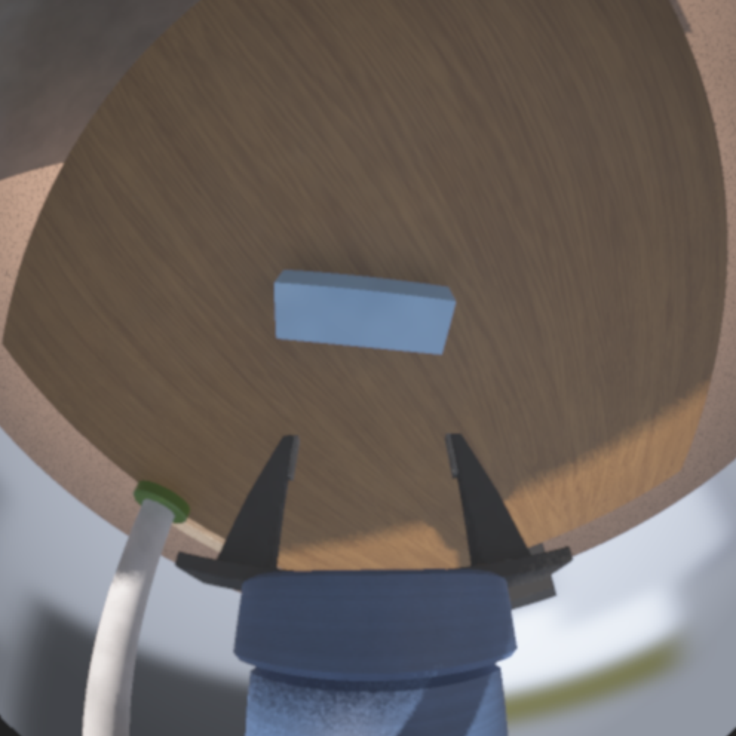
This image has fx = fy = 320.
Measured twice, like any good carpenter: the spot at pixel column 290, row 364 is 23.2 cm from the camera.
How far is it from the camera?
23.2 cm
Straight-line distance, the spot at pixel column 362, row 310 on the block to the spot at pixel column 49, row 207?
27.3 cm
